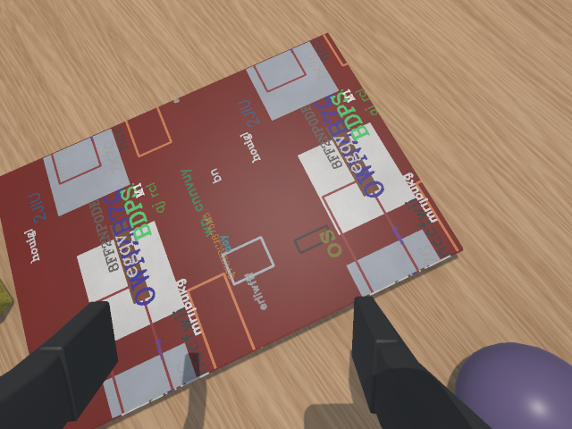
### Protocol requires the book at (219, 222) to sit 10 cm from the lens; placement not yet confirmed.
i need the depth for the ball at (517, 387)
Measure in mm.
Approx. 130 millimeters.

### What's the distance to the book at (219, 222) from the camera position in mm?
Approx. 197 millimeters.

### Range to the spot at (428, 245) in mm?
Approx. 184 millimeters.

